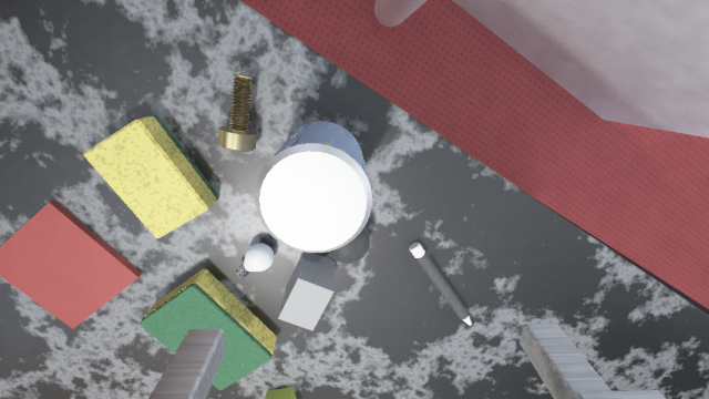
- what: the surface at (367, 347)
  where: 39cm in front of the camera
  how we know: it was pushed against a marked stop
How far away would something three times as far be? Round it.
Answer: 117cm
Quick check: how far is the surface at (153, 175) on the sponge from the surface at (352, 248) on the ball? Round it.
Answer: 18cm
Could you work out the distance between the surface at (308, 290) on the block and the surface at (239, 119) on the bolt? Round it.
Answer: 16cm
